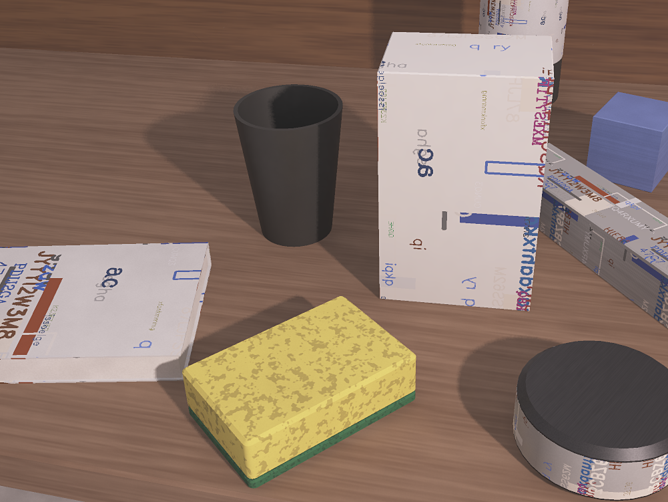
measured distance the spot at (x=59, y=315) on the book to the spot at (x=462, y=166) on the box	25.8 cm
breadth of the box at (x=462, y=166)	9.4 cm
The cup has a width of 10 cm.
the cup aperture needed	10 cm
